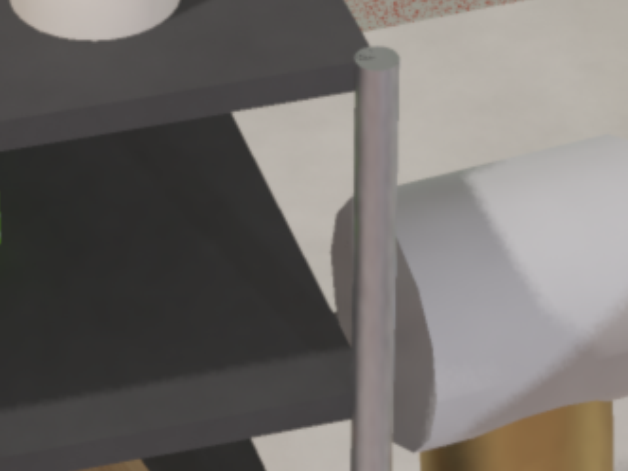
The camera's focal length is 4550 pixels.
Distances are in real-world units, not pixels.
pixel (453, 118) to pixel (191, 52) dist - 1.01 m
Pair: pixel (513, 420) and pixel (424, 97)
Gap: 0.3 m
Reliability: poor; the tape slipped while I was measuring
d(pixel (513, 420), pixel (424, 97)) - 0.86 m
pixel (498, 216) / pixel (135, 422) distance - 0.17 m
